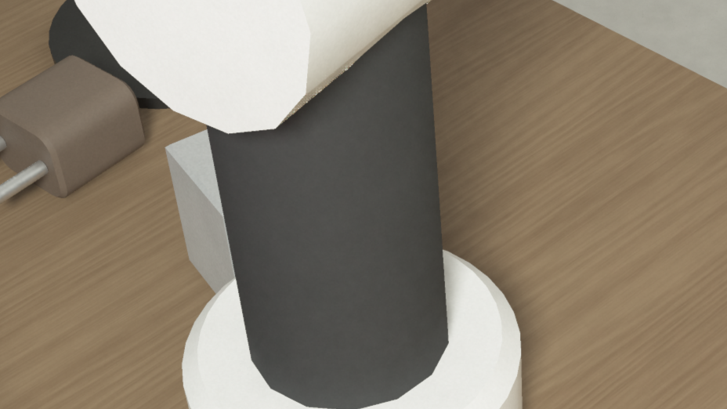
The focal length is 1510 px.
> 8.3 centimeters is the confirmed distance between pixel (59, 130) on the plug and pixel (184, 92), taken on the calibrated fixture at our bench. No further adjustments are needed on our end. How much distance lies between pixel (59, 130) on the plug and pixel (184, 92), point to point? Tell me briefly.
8.3 centimeters
